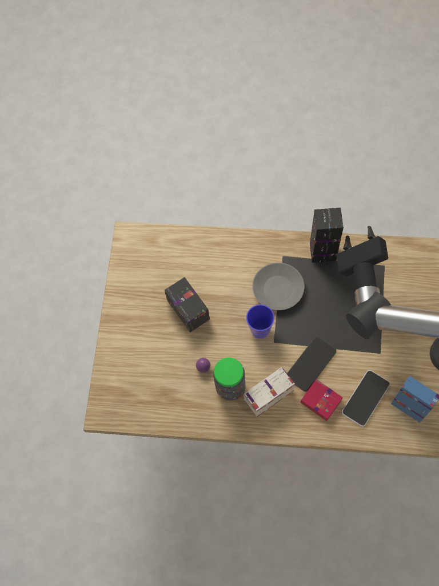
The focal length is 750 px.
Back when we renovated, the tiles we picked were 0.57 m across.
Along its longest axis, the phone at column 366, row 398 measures 0.15 m.
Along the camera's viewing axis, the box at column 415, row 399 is 1.96 m out.
